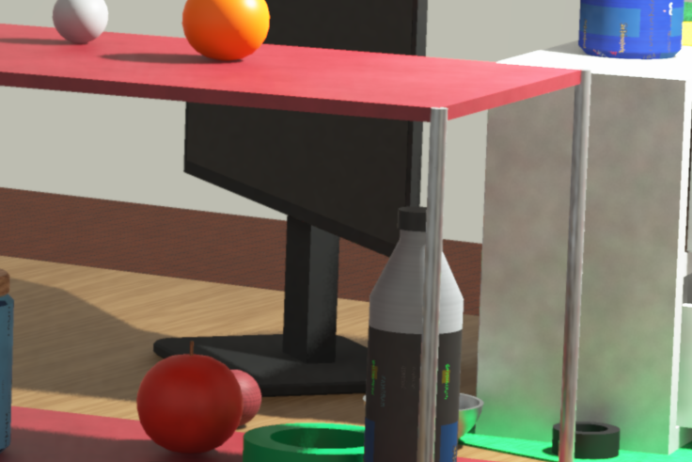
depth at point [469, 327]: 3.8 meters.
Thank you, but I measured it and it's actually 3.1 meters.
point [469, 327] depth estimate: 3.1 meters.
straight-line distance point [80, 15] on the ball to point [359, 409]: 0.4 meters.
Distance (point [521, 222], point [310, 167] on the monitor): 0.2 meters.
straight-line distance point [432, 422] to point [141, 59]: 0.3 meters.
